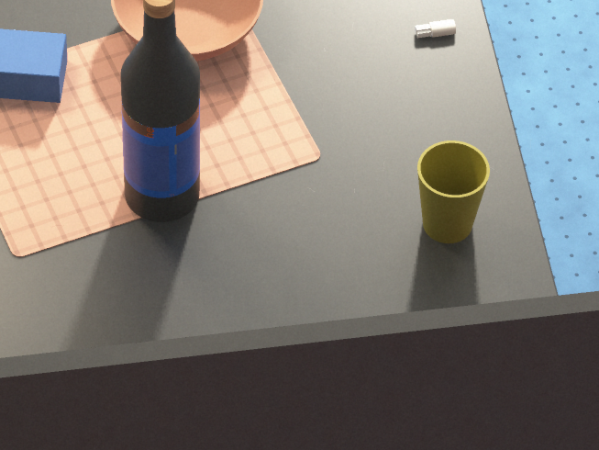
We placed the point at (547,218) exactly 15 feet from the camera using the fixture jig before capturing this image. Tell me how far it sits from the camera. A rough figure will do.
The answer is 15 feet.
